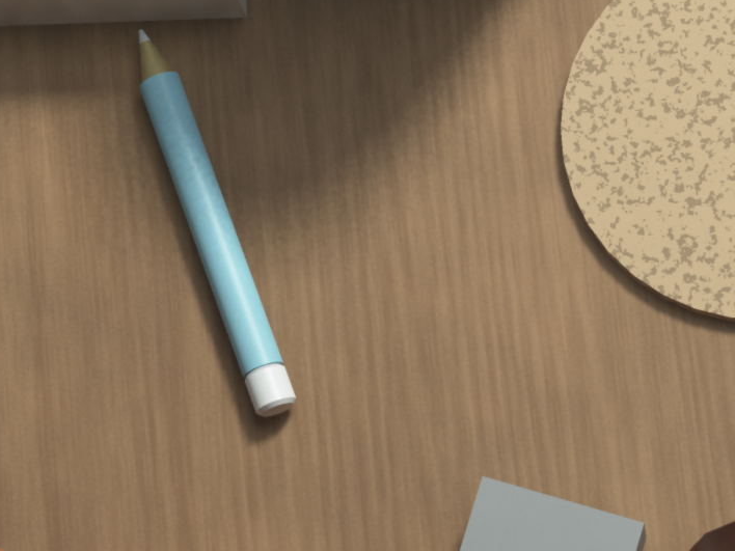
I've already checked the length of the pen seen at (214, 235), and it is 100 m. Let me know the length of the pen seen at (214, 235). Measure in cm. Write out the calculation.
100 m can't be right, so I'll go by the picture.
Depth ≈ 80.3 cm
Edges: (139, 30), (279, 413)
Size in pixels = √((279 − 139)² + (413 − 30)²) = 408 px
Focal length ≈ 3370 px
True size = depth × size in pixels / focal length = 80.3 × 408 / 3370 = 9.7 cm
